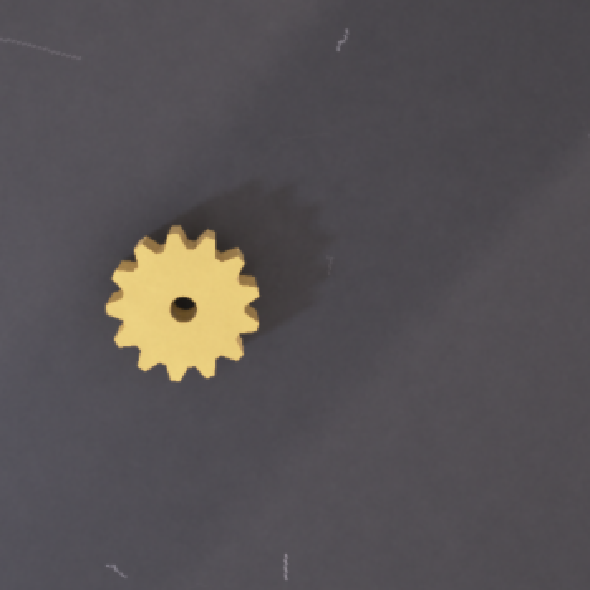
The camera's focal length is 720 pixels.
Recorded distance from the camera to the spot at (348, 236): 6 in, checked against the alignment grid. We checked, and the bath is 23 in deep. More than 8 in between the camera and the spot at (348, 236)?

Nope

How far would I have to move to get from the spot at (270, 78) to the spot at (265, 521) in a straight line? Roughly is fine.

4 in

